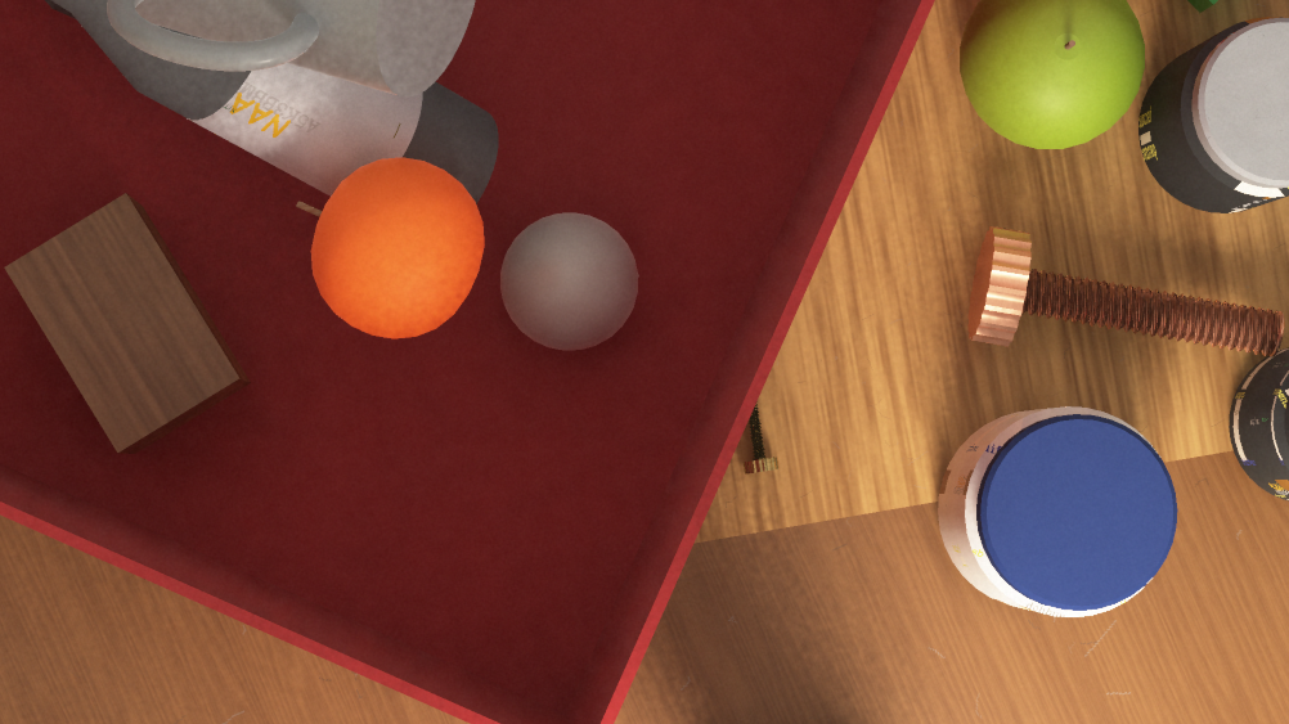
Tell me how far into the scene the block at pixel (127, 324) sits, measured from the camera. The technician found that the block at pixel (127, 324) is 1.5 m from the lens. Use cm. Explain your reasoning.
Distance ≈ 150.0 cm (given)
Answer: 150.0 cm
